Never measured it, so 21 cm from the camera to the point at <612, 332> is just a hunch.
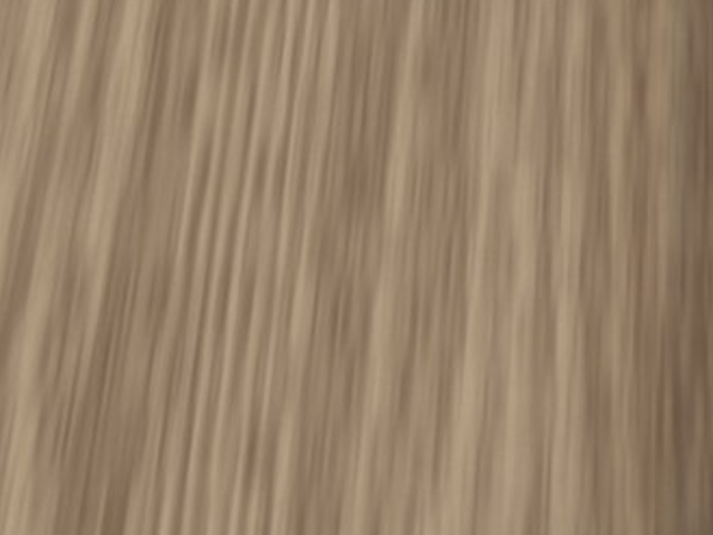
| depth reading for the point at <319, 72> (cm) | 20 |
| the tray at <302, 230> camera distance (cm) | 19 |
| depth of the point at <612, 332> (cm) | 19 |
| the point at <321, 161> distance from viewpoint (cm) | 19 |
